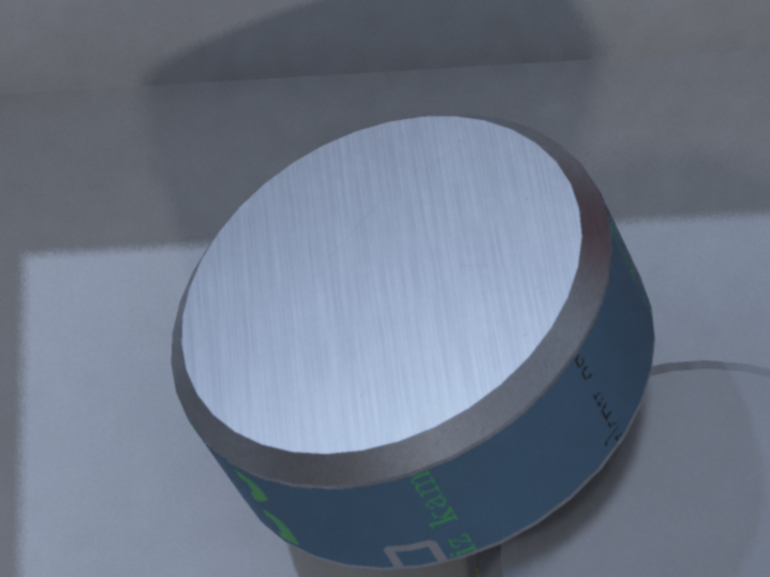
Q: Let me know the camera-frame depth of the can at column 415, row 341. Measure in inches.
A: 18.3 inches
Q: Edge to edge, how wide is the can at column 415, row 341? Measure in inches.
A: 3.2 inches
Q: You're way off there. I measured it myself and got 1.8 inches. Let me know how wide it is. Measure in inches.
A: 1.8 inches
